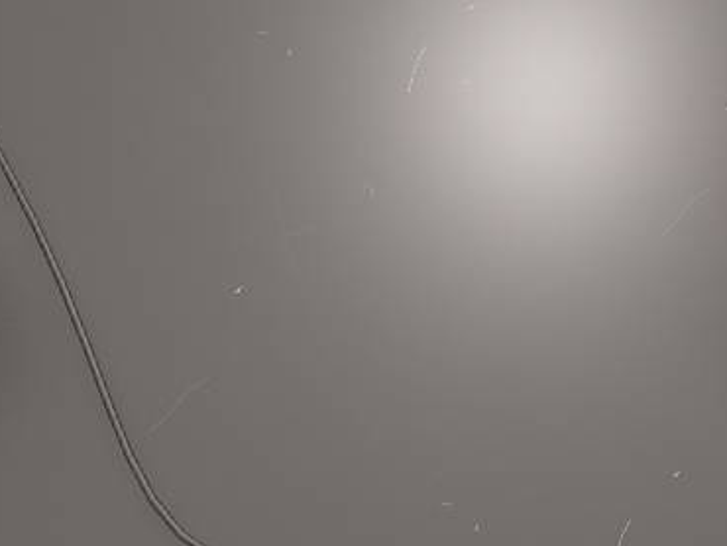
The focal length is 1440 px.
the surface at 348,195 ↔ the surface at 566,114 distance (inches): 4.1
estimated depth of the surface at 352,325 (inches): 24.2
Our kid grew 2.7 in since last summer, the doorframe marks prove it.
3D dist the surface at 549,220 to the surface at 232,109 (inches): 5.9
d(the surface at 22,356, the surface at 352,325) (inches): 5.5
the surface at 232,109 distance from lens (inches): 25.6
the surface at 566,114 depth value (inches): 25.1
